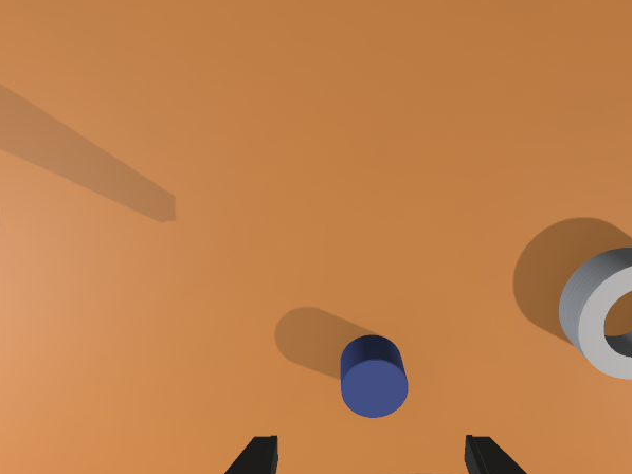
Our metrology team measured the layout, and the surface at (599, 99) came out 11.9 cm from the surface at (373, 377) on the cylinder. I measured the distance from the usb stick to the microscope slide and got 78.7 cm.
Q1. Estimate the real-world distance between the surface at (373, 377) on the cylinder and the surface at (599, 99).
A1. 11.9 cm

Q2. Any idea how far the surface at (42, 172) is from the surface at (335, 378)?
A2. 12.5 cm

